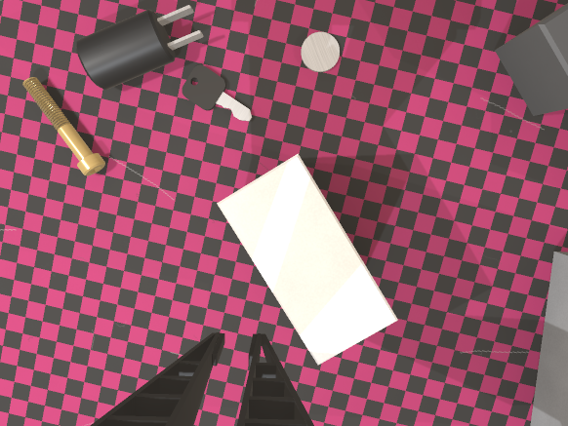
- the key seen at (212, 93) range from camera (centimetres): 20.7
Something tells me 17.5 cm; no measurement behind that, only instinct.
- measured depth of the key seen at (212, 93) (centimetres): 20.7
